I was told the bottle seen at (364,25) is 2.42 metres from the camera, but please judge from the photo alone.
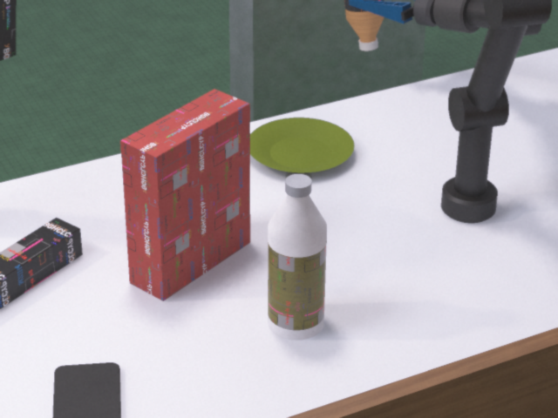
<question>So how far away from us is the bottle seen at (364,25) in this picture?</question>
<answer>2.21 metres</answer>
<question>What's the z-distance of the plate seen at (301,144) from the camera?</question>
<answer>2.04 metres</answer>
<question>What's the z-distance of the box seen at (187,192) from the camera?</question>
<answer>1.69 metres</answer>
